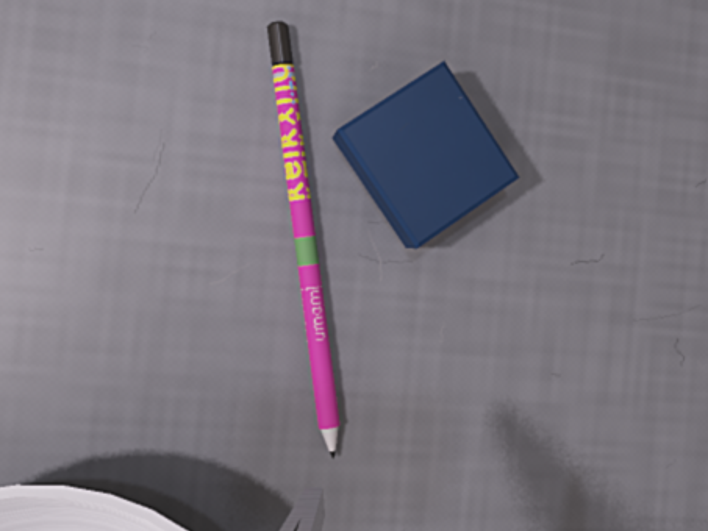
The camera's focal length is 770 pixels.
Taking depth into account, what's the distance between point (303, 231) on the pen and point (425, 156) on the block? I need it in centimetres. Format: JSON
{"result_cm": 4.8}
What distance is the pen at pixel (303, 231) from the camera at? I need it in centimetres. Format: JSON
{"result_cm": 25.8}
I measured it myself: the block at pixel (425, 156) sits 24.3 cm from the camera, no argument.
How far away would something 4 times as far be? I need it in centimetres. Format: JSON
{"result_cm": 97.2}
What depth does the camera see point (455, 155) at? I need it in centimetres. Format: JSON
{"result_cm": 24.4}
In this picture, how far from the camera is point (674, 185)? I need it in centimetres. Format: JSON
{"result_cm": 27.7}
